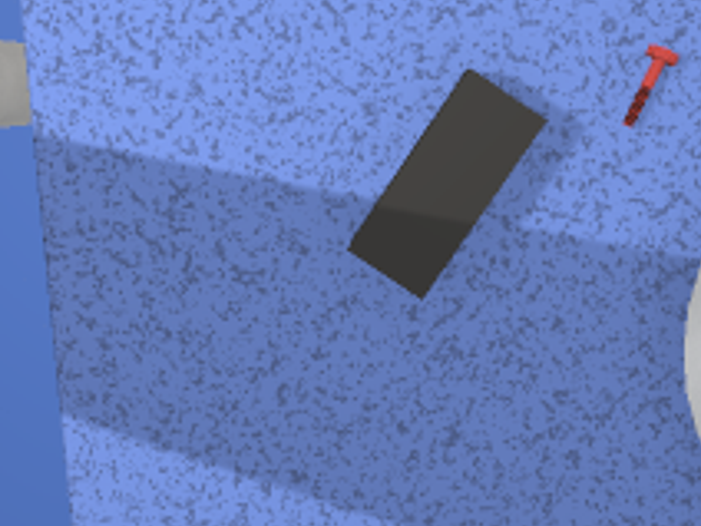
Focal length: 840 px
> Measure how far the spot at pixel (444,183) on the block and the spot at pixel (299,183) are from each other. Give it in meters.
~0.076 meters
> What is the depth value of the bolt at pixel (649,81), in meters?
~0.371 meters
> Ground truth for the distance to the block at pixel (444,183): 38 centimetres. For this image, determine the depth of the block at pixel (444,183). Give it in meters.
0.38 meters
